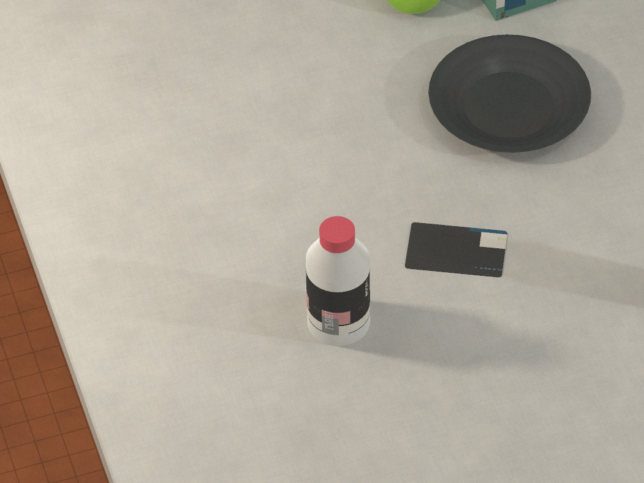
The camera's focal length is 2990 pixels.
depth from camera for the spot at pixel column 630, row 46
The spot at pixel column 630, row 46 sits about 9.2 feet away.
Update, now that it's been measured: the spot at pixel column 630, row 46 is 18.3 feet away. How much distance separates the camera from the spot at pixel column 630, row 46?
18.3 feet.
